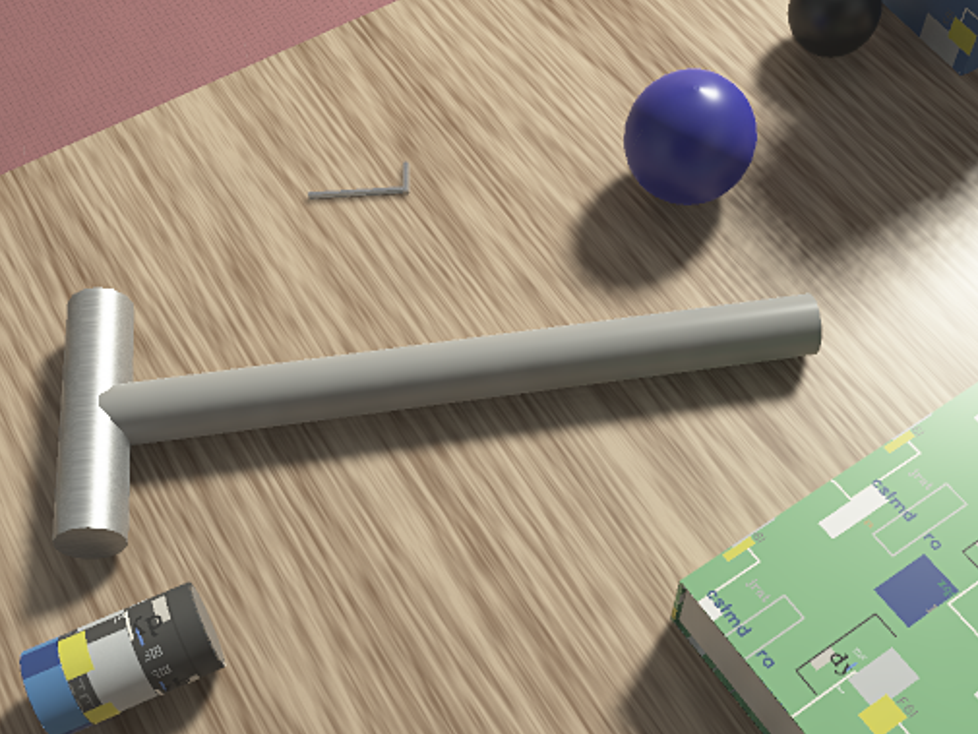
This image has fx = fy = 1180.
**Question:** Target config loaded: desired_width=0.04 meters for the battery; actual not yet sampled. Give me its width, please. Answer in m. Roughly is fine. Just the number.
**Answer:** 0.03

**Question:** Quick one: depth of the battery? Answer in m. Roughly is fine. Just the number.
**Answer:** 0.4

